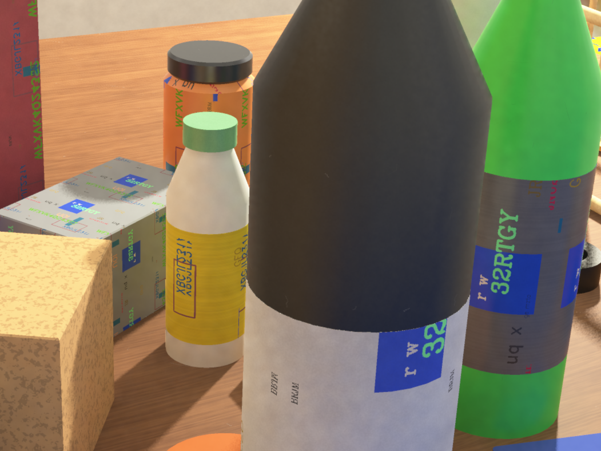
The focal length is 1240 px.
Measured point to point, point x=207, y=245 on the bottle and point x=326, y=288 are 25.3 cm apart.
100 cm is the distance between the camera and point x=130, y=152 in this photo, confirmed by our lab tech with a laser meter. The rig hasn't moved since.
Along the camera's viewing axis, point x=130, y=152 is 100 cm out.
